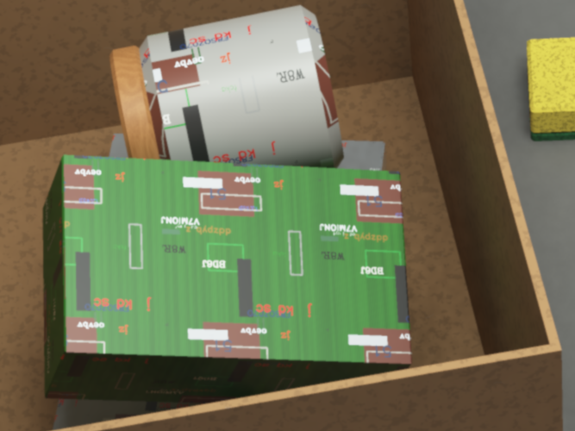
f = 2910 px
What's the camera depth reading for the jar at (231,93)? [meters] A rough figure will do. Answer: Depth: 1.4 meters.
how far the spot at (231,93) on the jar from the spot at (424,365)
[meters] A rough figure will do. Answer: roughly 0.2 meters
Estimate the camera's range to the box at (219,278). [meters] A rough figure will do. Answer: Roughly 1.4 meters.
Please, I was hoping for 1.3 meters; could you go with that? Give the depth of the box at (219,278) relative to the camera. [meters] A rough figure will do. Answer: Maybe 1.4 meters.
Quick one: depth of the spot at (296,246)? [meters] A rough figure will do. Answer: 1.4 meters from the camera.
